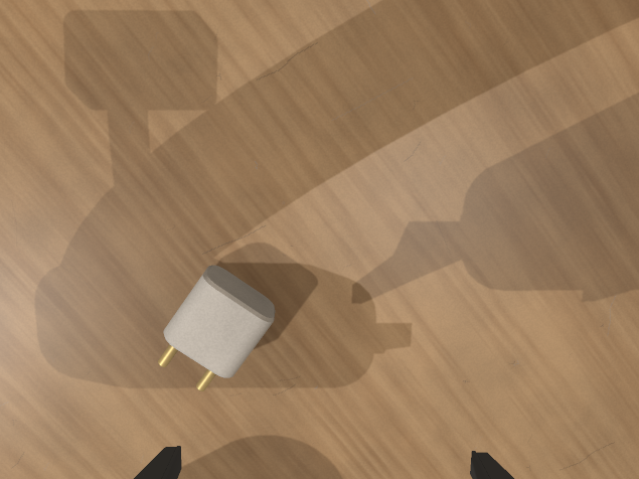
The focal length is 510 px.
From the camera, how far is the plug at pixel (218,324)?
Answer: 0.196 m
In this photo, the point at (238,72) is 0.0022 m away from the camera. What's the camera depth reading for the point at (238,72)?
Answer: About 0.204 m, going by the photo. Is 0.0022 m a typo?
